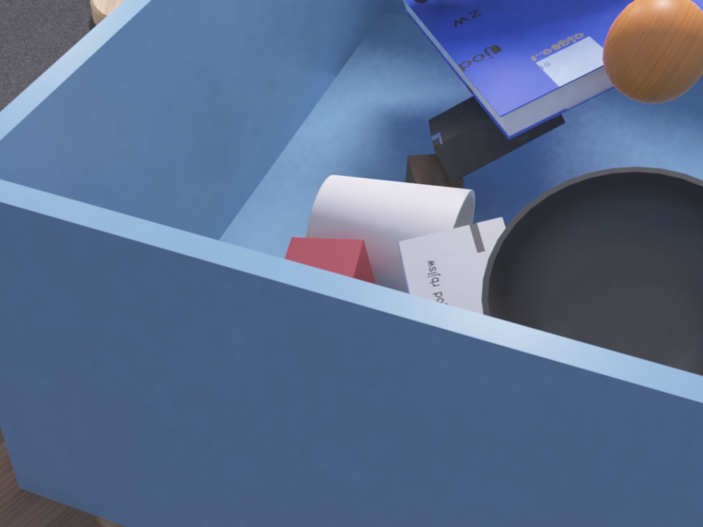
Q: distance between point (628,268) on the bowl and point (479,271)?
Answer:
The segment joining point (628,268) on the bowl and point (479,271) has a length of 93 mm.
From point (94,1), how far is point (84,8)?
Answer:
A string stretched from point (94,1) to point (84,8) would measure 2272 mm.
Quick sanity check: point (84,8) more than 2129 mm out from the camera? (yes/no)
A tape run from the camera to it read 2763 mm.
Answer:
Yes
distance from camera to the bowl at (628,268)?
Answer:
The z-distance from the camera to the bowl at (628,268) is 486 mm.
